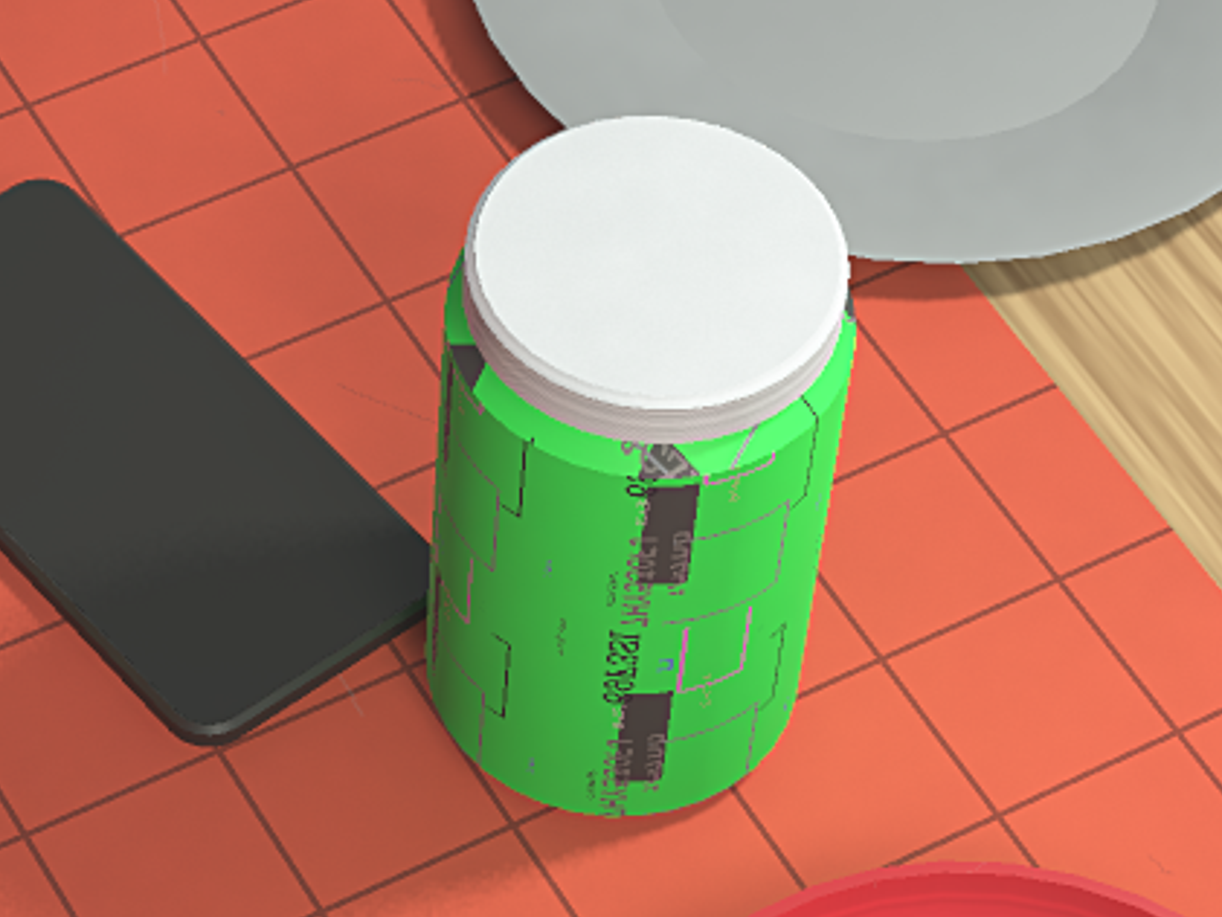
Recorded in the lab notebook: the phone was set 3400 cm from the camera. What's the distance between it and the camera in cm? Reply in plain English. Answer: It looks closer to 110.2 cm, so I'd double-check that 3400 cm.
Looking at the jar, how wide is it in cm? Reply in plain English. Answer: Looks like 8.2 cm.
